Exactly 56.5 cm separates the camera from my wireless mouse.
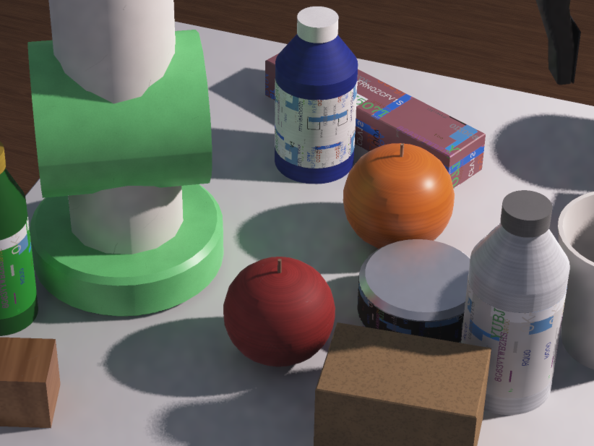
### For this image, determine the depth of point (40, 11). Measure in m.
2.846

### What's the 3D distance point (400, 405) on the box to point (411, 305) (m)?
0.124

